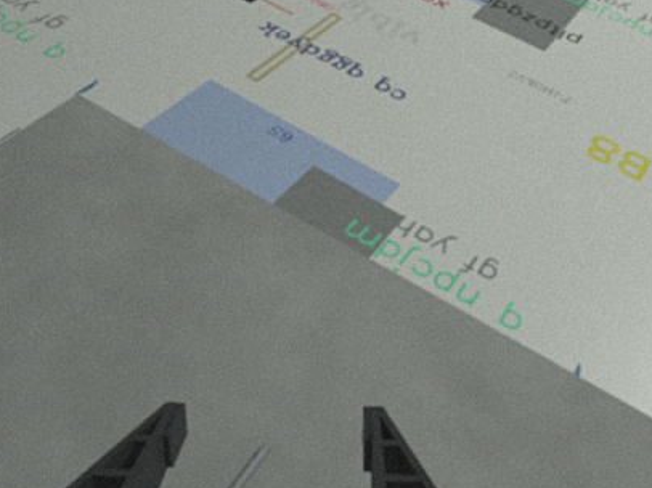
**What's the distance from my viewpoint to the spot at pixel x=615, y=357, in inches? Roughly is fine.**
About 14 in.

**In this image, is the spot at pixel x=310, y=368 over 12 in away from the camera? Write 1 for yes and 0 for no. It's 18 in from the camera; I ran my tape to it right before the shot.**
1.

